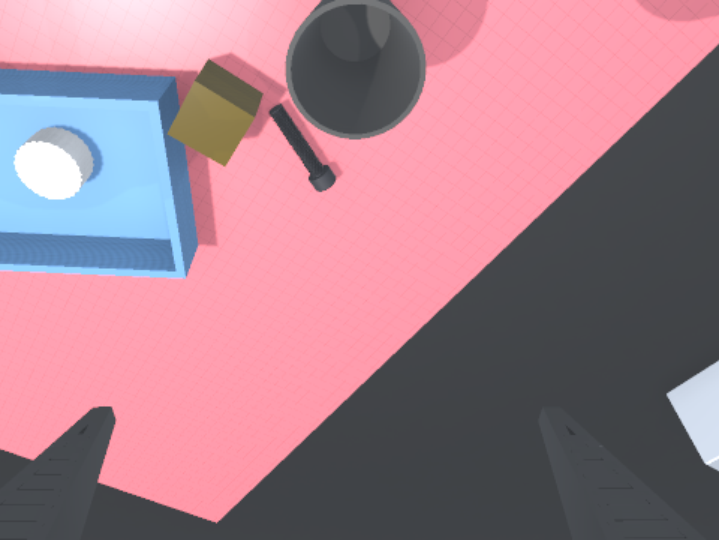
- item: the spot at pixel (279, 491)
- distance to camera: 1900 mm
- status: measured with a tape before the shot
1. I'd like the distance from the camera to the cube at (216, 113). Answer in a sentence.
The camera sees the cube at (216, 113) at a depth of 331 mm.
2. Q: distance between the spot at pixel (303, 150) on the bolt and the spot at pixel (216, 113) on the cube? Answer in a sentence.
The segment joining the spot at pixel (303, 150) on the bolt and the spot at pixel (216, 113) on the cube has a length of 65 mm.
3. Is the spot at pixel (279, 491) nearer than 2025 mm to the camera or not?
yes
